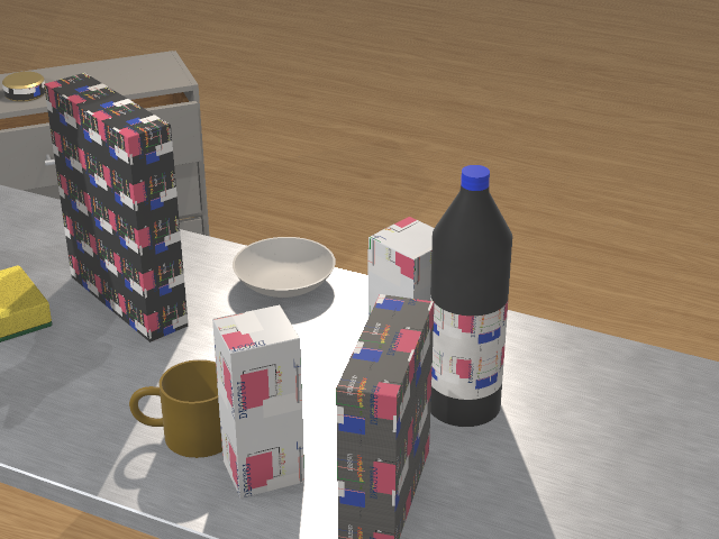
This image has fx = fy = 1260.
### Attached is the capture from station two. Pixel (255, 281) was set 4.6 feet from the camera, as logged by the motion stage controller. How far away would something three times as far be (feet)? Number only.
13.8

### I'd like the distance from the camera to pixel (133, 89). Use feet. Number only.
7

